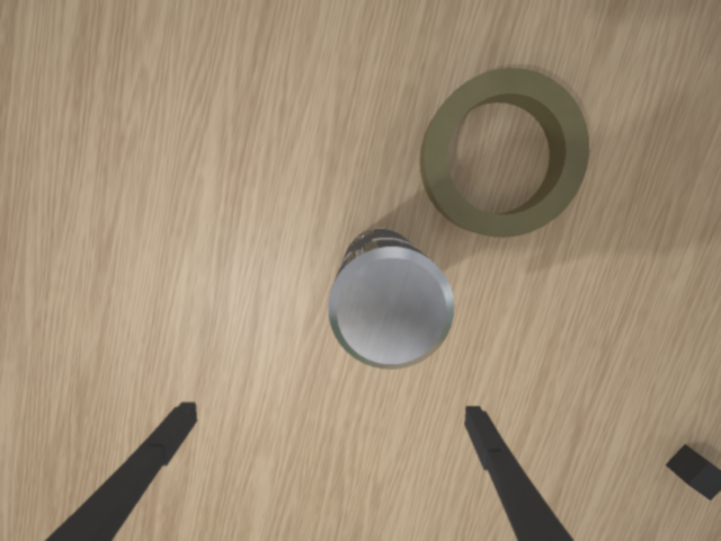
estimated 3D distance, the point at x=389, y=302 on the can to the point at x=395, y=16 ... 212 mm.
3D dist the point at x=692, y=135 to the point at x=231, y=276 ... 342 mm.
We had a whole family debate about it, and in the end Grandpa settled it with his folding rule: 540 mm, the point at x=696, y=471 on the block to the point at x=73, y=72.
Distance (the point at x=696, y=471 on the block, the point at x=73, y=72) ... 540 mm.
